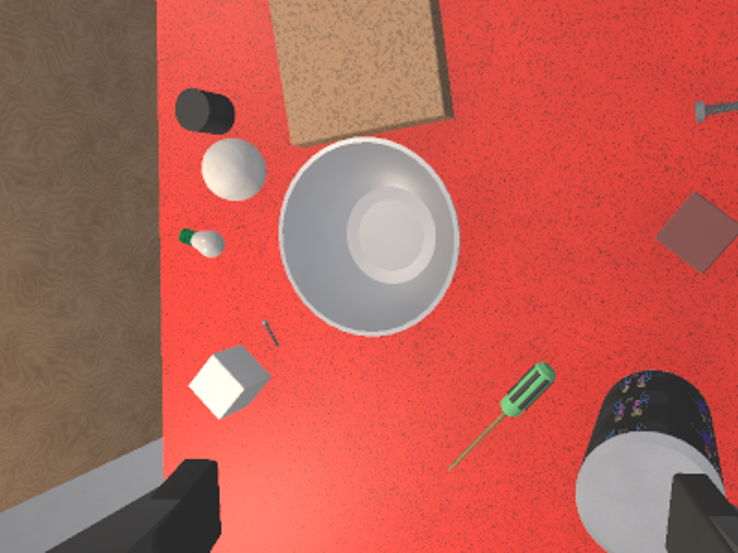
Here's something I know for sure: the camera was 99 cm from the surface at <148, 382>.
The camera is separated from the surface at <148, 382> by 99 cm.
